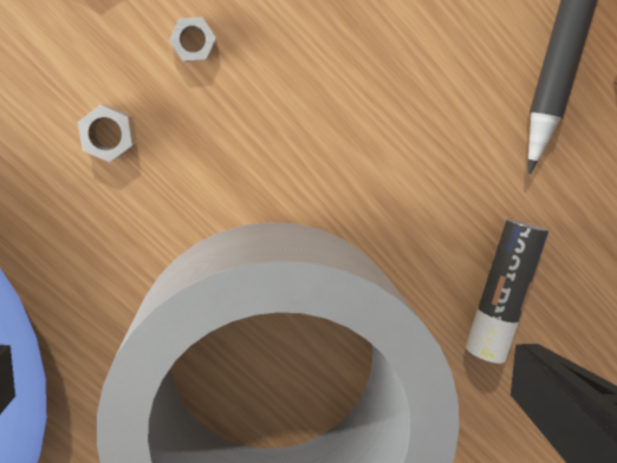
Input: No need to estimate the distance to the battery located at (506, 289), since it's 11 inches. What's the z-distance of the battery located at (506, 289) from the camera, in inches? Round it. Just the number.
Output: 11
